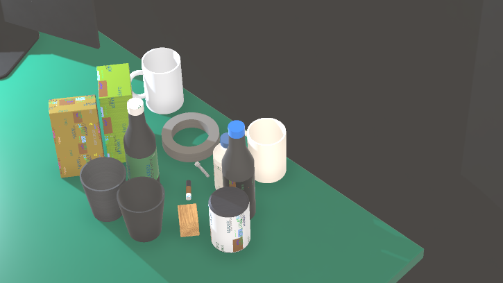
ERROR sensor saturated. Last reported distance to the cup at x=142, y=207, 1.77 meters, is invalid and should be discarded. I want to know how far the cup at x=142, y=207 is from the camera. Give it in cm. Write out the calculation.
Actual size ~ 7.8 cm
Edges: (121, 209), (163, 209)
Size in the image = 163 - 121 = 42 px
Focal length ~ 1330 px
Depth = focal length * actual size / size in the image = 1330 * 7.8 / 42 = 247.0 cm
